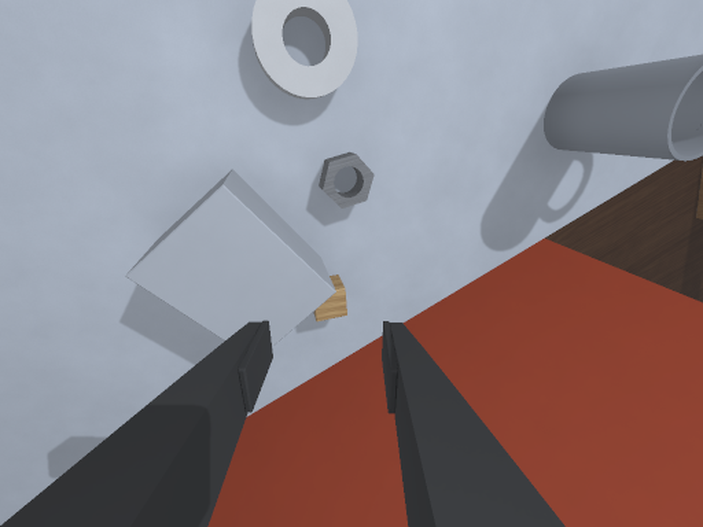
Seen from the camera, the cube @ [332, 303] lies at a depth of 28cm.
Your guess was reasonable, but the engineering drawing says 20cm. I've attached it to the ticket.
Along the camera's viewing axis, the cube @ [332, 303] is 20cm out.
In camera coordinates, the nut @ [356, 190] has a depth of 19cm.
